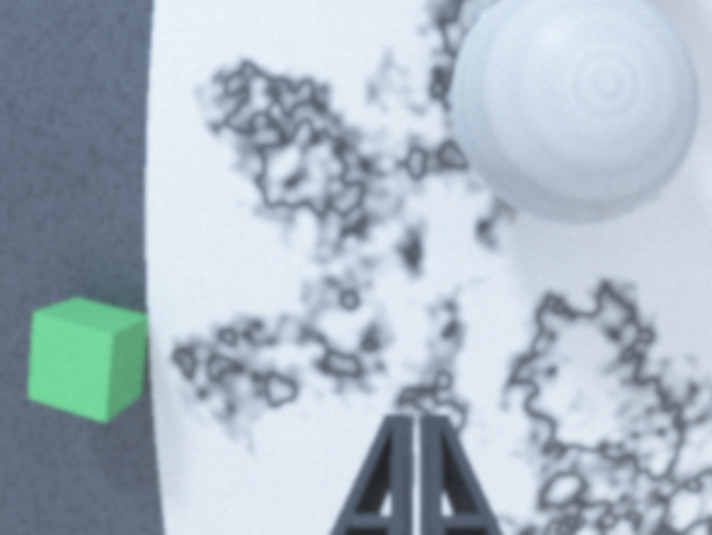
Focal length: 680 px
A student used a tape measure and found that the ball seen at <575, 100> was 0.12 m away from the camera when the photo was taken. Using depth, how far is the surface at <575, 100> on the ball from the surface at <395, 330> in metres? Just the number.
0.087
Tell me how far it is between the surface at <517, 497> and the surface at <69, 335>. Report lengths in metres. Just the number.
0.134
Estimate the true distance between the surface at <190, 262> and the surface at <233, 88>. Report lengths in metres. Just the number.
0.05
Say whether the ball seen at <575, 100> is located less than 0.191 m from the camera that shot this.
yes
